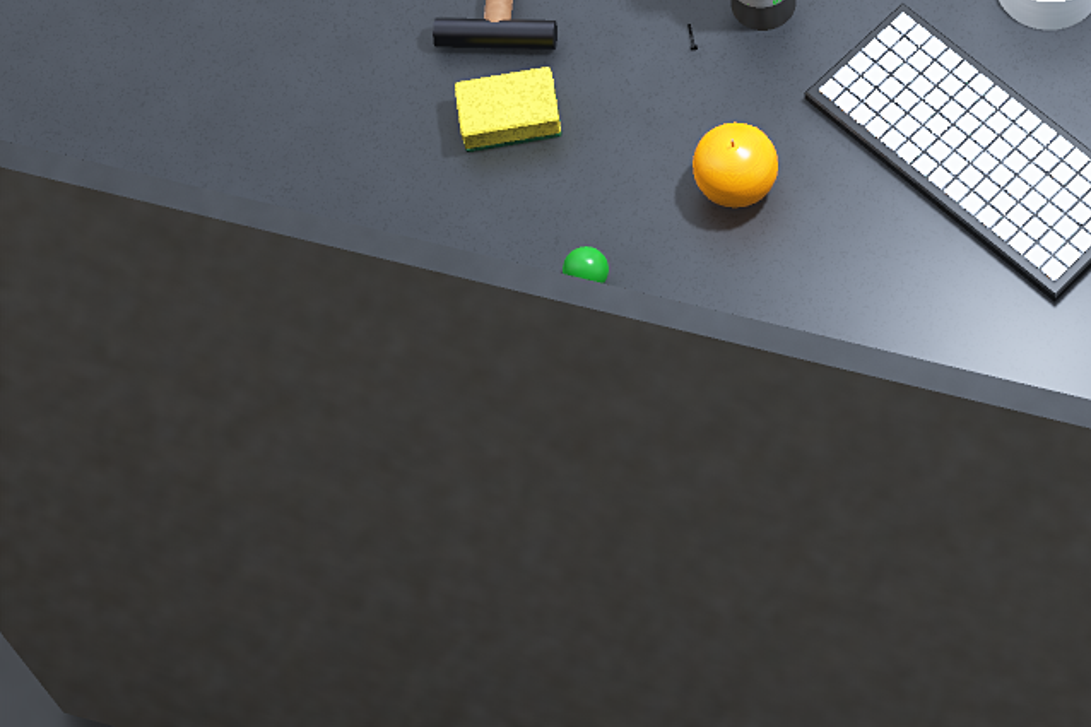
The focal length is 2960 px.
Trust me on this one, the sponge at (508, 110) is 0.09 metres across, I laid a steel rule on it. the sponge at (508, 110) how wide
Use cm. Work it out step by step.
Actual span ≈ 9.0 cm (your figure)
Answer: 9.0 cm
